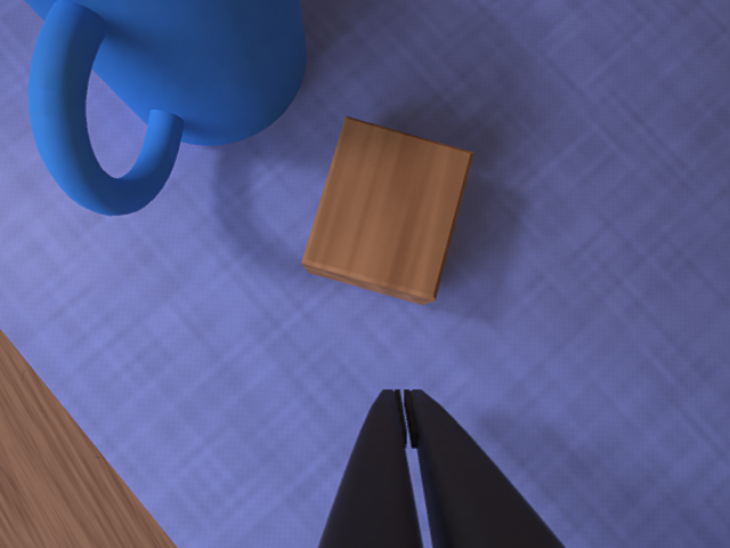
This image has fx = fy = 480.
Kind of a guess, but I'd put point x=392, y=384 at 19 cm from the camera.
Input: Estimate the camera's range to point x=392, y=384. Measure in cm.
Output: 16.1
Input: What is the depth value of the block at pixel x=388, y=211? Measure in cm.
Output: 14
